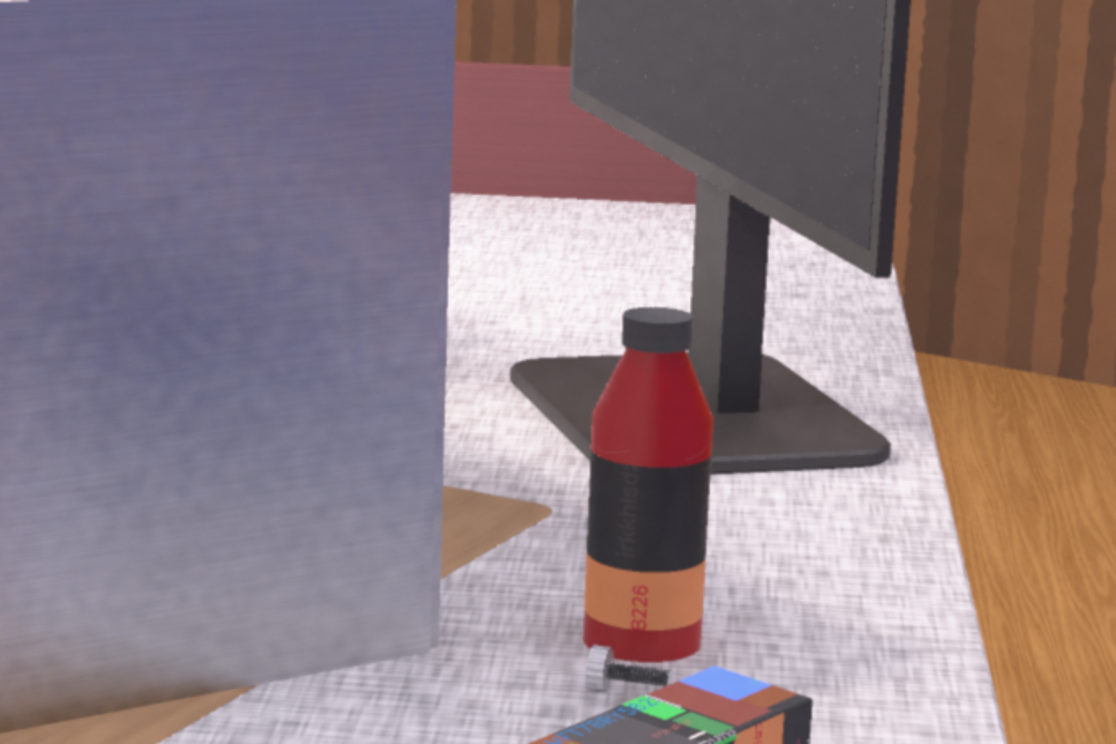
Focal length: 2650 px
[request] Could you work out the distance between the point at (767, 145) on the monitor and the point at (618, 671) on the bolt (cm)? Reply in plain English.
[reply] The distance is about 37.6 cm.
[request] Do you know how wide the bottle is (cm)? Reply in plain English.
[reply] About 5.1 cm.
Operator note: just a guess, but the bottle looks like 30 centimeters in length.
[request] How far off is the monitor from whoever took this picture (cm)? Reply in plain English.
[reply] 137.3 cm.
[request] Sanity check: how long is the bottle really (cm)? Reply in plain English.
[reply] It measures roughly 15.4 cm.
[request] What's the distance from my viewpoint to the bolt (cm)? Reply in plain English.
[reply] Roughly 110.4 cm.
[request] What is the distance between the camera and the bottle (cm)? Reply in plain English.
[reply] 112.5 cm, roughly.
